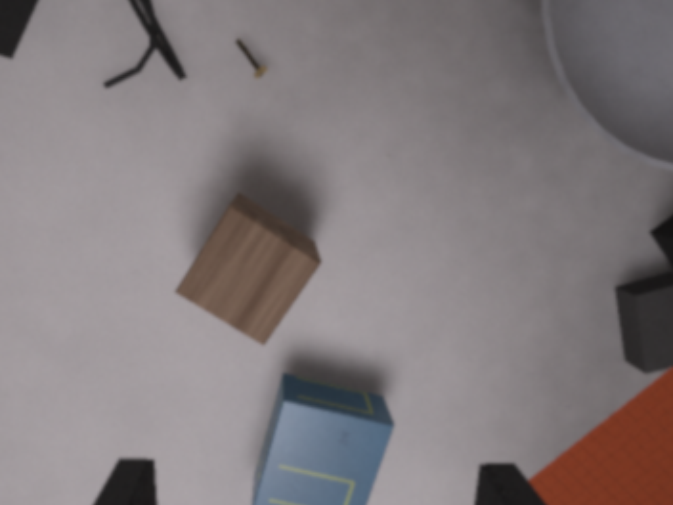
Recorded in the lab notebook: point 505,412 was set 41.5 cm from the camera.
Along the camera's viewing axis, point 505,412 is 41.5 cm out.
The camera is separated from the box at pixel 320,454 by 35.8 cm.
